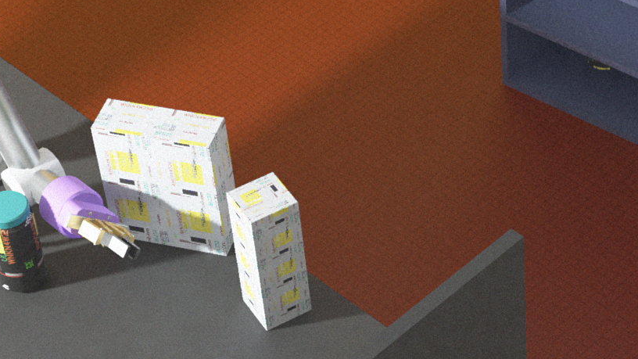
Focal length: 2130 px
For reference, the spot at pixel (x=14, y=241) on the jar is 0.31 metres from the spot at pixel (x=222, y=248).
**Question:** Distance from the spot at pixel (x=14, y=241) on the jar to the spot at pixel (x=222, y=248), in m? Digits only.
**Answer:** 0.31

